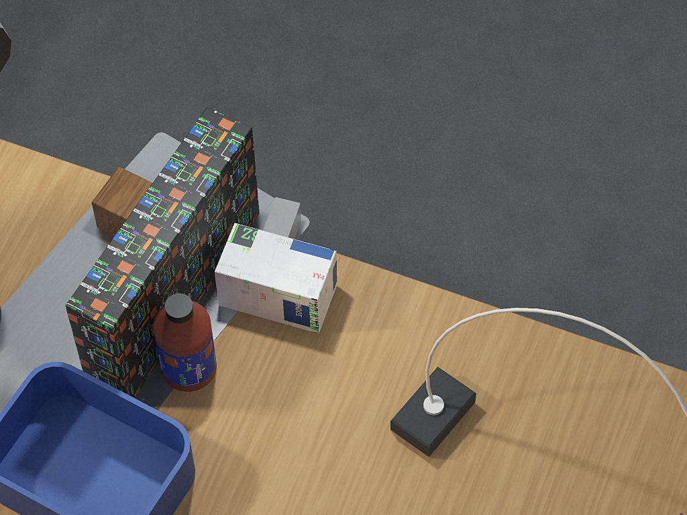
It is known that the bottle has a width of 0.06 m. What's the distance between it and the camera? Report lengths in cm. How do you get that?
Real size = 6.0 cm (your figure)
Edge pixels: (156, 346), (212, 338)
Size in the image = sqrt((212 - 156)^2 + (346 - 338)^2) = 57 px
Focal length ≈ 1980 px
Depth = focal length * real size / size in the image = 1980 * 6.0 / 57 = 208.4 cm
